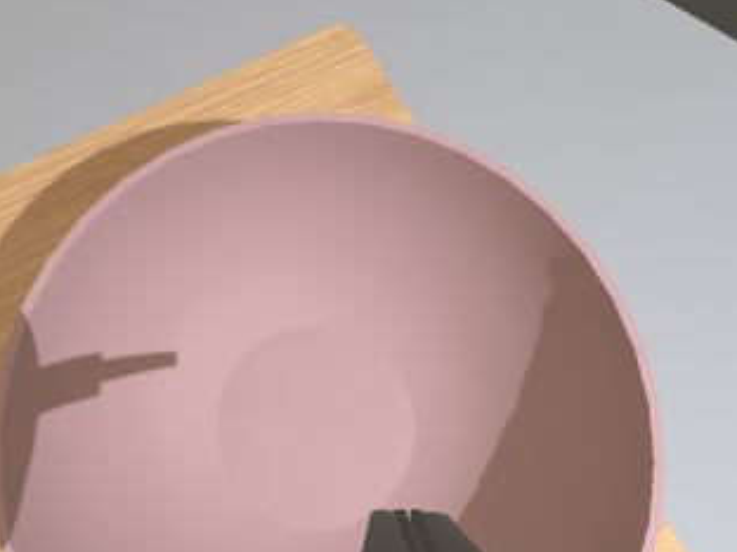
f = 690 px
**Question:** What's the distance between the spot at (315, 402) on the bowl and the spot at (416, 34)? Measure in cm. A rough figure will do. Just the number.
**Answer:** 16

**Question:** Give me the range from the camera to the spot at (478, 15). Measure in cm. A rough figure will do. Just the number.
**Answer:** 31

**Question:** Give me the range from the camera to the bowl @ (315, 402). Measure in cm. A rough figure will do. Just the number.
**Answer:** 25

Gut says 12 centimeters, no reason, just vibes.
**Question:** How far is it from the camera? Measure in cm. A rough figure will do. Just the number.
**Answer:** 25

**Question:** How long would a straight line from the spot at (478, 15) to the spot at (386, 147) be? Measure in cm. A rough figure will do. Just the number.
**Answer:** 12

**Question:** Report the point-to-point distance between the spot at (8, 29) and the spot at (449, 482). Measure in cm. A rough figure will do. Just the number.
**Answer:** 25

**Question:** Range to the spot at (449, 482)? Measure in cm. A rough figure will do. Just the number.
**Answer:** 25

